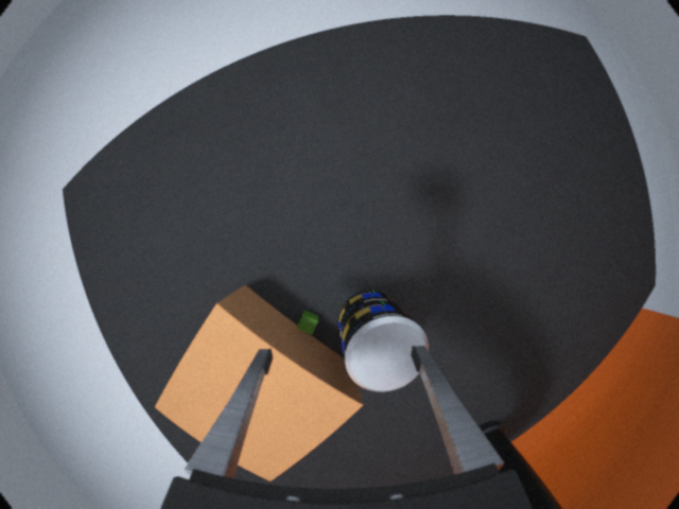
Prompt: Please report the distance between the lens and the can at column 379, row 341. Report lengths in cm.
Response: Somewhere near 19.9 centimetres.

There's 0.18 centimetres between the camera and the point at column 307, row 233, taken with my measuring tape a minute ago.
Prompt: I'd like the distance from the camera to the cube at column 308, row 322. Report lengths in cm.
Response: I'd say 28.7 centimetres.

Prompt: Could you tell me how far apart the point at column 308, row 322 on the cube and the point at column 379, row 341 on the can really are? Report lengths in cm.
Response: My estimate is 11.2 centimetres.

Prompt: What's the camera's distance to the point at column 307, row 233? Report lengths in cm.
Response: 0.18 centimetres can't be right. It looks like about 29.8 centimetres.

